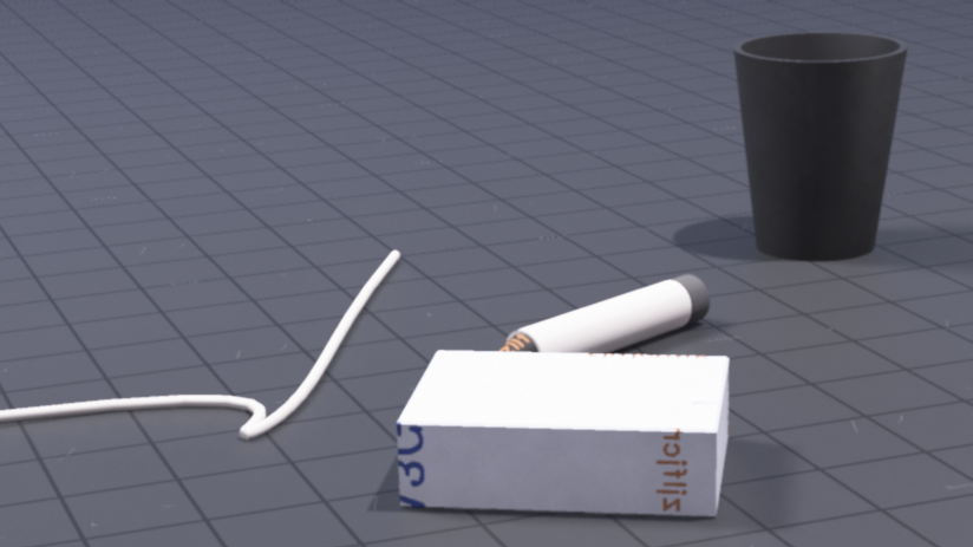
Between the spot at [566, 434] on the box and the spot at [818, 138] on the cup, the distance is 29.2 centimeters.
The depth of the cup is 90.3 centimeters.
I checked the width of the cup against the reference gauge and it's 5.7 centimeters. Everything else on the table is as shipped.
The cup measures 5.7 centimeters across.
